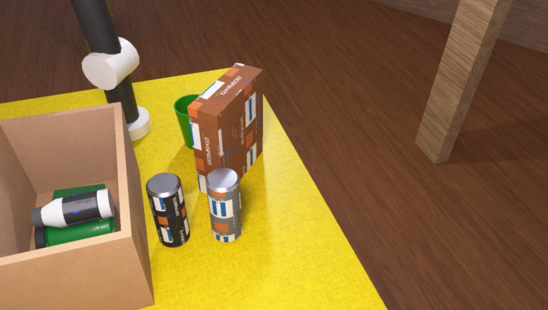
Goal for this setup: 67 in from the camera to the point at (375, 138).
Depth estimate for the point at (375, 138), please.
85.1 in
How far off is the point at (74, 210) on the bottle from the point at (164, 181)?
5.2 in
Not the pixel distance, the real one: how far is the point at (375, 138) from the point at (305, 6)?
66.5 in
